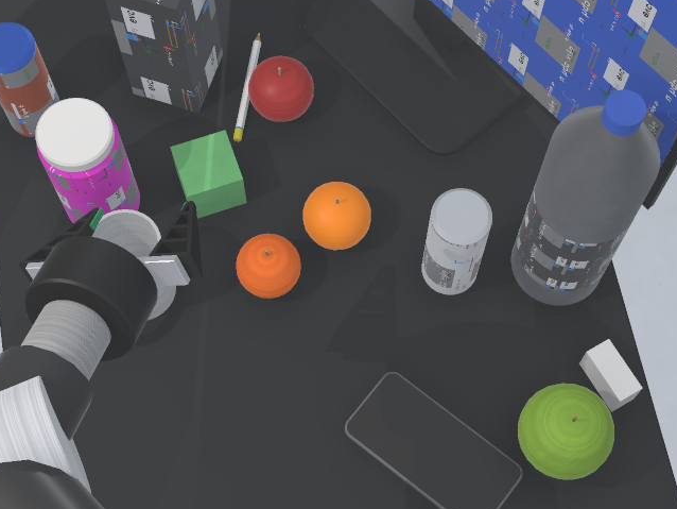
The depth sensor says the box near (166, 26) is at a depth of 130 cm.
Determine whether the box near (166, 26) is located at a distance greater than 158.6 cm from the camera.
No
